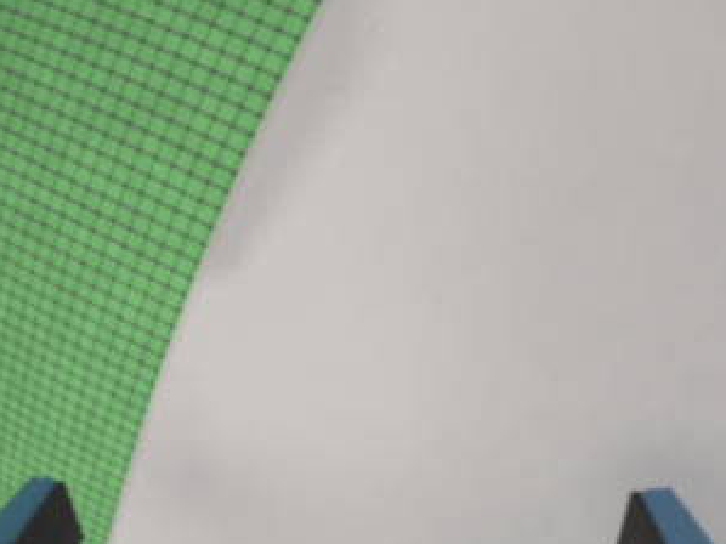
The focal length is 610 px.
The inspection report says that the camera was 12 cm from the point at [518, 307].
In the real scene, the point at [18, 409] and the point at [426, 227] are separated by 114.1 cm, point to point.
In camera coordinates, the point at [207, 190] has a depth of 85.8 cm.
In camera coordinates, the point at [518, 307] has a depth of 12 cm.
